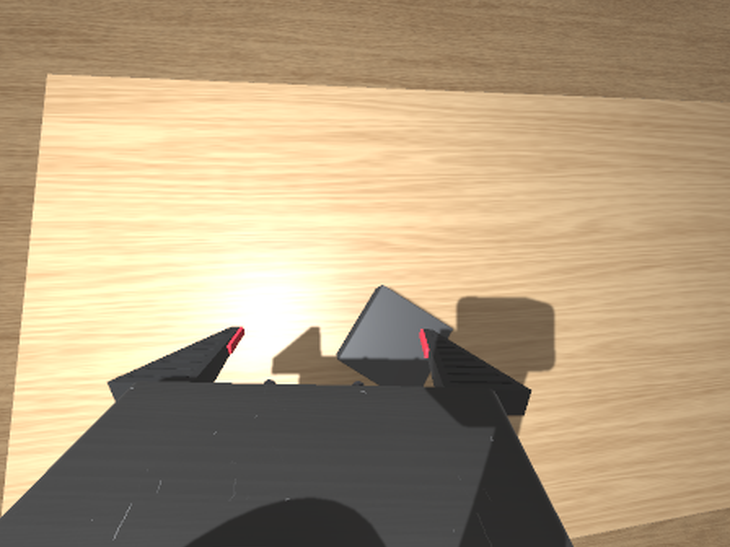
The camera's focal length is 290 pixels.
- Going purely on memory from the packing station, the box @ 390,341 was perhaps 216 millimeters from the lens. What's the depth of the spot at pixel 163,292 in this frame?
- Looks like 309 millimeters.
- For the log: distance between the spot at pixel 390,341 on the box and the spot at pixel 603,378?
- Straight line: 285 millimeters.
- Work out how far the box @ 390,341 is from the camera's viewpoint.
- Roughly 291 millimeters.
